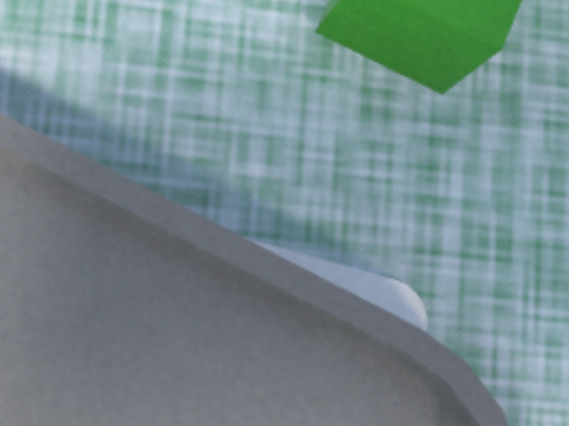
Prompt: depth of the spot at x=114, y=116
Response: 22.5 cm.

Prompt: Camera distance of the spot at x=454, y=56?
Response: 22.3 cm.

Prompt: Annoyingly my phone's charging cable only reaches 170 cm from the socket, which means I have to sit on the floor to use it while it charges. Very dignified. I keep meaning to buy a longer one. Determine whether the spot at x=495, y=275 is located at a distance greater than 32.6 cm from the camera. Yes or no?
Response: No.

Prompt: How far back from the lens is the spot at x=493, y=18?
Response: 21.4 cm.

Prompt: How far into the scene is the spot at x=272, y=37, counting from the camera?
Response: 23.6 cm.

